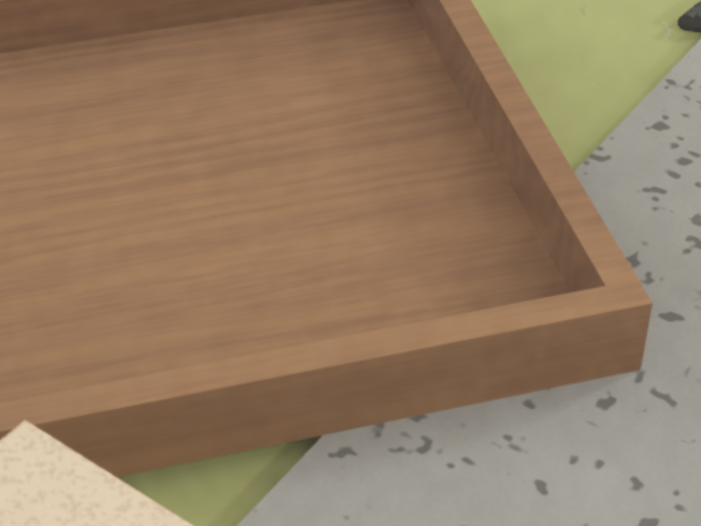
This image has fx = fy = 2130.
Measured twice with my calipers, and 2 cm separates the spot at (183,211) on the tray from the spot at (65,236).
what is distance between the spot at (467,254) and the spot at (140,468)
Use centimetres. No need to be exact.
7 cm

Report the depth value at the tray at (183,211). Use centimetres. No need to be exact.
35 cm

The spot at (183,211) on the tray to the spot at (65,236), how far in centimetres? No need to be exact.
2 cm

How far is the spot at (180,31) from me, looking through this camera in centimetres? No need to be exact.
39 cm

